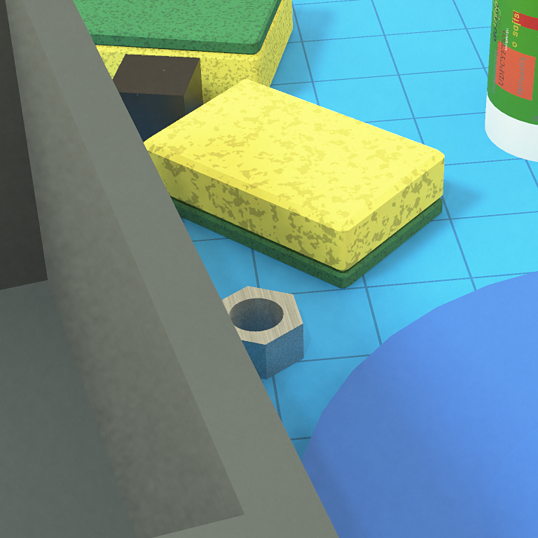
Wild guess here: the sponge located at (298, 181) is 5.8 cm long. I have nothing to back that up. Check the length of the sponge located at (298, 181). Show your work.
Depth ≈ 50.7 cm
Edge pixels: (158, 133), (419, 230)
Apparent span = √((419 − 158)² + (230 − 133)²) = 278 px
Focal length ≈ 1500 px
Physical span = depth × apparent span / focal length = 50.7 × 278 / 1500 = 9.4 cm
